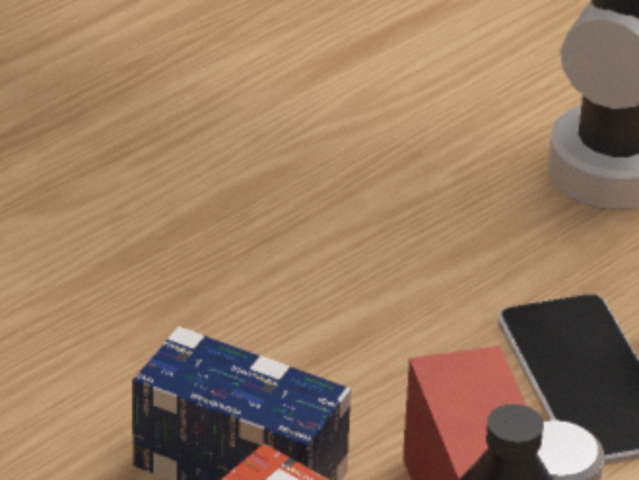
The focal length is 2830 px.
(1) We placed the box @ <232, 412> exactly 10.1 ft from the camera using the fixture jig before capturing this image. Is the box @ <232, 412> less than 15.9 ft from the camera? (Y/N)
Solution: Y
